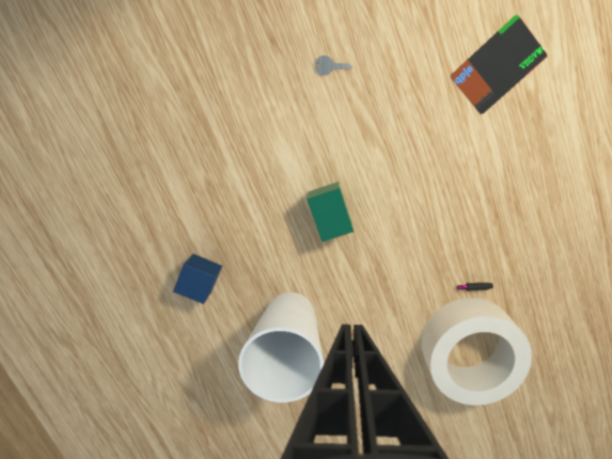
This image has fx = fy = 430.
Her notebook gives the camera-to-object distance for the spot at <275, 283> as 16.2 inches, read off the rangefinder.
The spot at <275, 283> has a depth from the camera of 16.2 inches.
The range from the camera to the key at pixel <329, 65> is 13.9 inches.
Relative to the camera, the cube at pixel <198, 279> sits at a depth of 15 inches.
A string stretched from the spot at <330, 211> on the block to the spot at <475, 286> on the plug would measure 6.3 inches.
